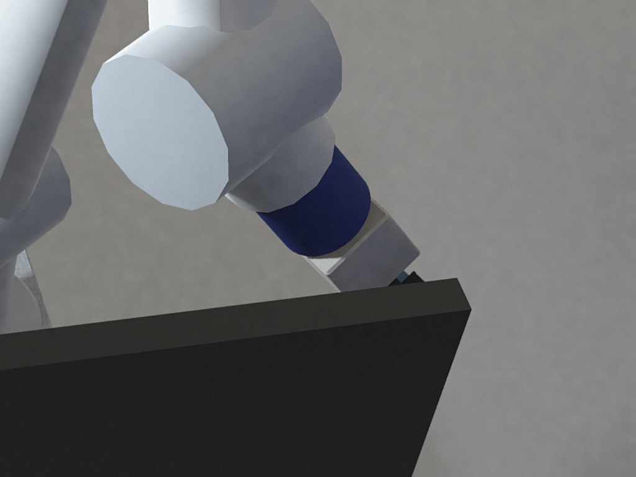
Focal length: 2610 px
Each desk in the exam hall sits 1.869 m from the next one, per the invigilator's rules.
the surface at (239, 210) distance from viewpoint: 3.153 m.
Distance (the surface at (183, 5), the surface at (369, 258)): 0.205 m.
